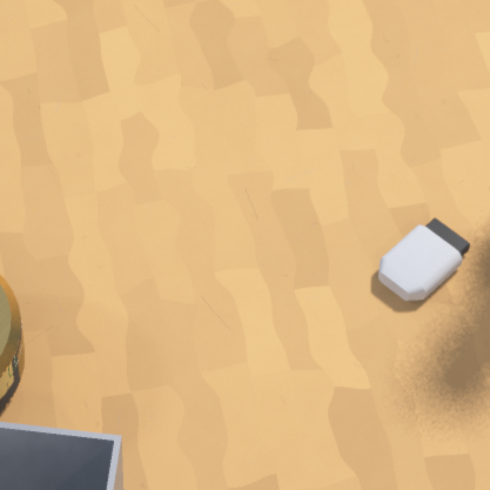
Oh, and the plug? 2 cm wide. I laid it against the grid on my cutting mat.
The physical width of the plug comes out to 2 cm.
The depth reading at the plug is 65 cm.
